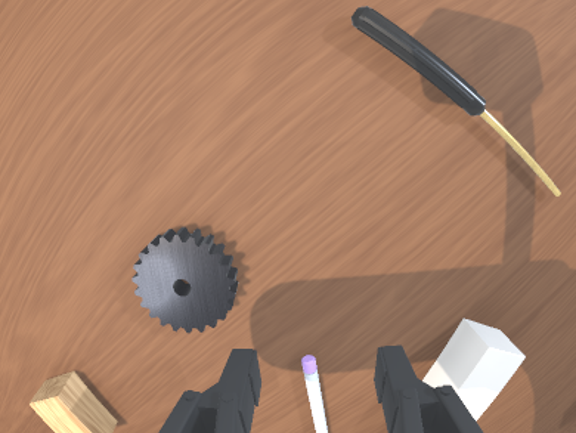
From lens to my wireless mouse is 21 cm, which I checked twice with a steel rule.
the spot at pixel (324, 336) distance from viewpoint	18.1 cm.
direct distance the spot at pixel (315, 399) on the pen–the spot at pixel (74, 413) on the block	16.1 cm.
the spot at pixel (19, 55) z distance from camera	13.2 cm.
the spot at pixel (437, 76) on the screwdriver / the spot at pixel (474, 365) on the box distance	15.5 cm.
